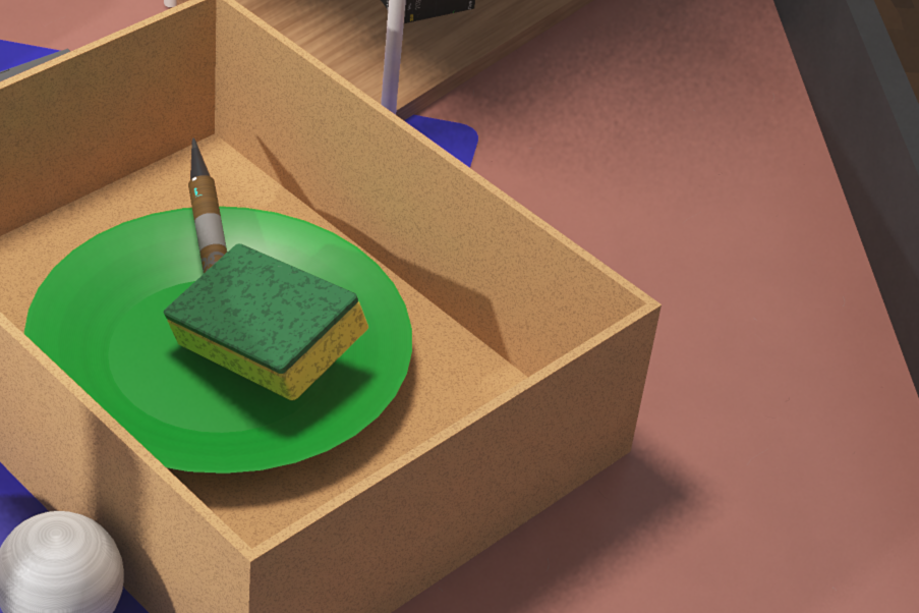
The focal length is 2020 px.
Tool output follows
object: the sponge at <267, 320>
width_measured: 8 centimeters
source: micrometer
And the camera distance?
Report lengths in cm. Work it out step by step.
Real size: about 8.0 cm (your figure)
Endpoints: (239, 374), (291, 266)
Apparent size = sqrt((291 - 239)^2 + (374 - 266)^2) = 120 px
Distance = focal length * real size / apparent size = 2020 * 8.0 / 120 = 134.7 cm
